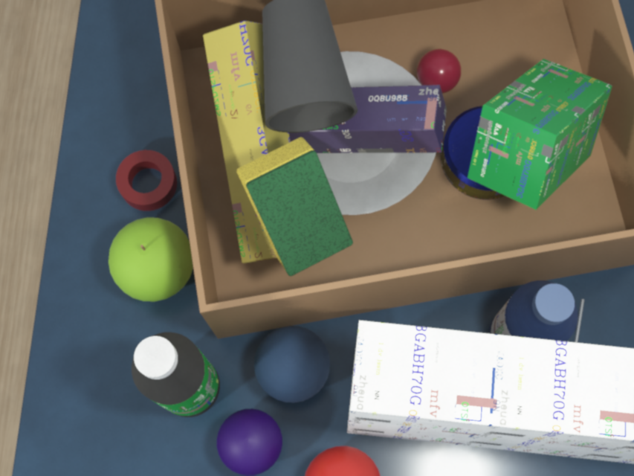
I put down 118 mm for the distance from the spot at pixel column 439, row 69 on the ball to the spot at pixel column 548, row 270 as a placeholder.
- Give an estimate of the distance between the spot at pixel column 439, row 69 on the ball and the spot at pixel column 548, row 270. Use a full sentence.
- Taking depth into account, the spot at pixel column 439, row 69 on the ball and the spot at pixel column 548, row 270 are 215 mm apart.
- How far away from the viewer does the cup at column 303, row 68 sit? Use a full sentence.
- The cup at column 303, row 68 sits 775 mm from the camera.
